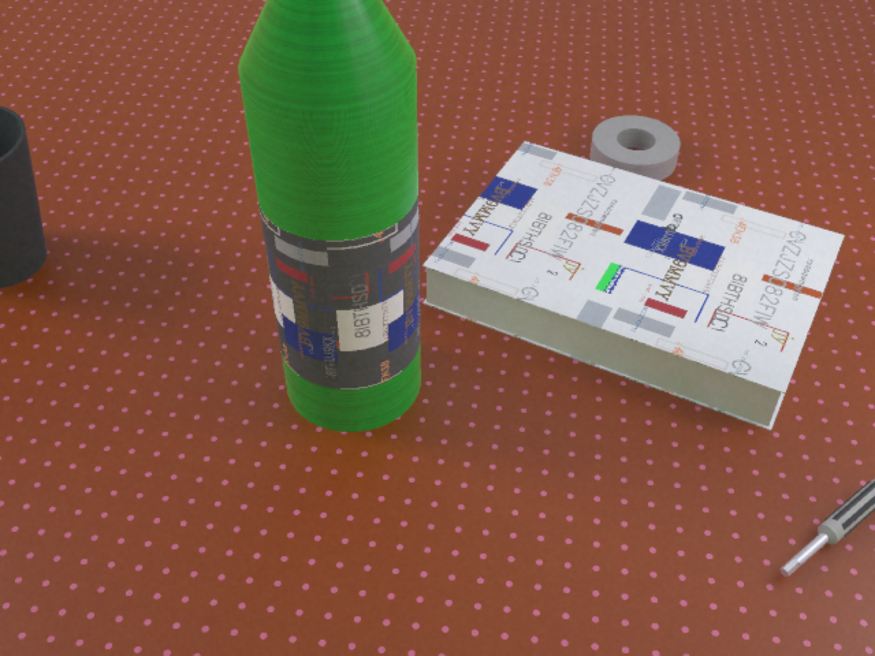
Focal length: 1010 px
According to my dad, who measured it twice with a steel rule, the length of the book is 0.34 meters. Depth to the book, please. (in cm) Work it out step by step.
Physical span ≈ 34.0 cm, as given
Edges: (469, 209), (807, 333)
Span in pixels = √((807 − 469)² + (333 − 209)²) = 360 px
Depth = focal length × physical span ÷ span in pixels = 1010 × 34.0 ÷ 360 = 95.4 cm
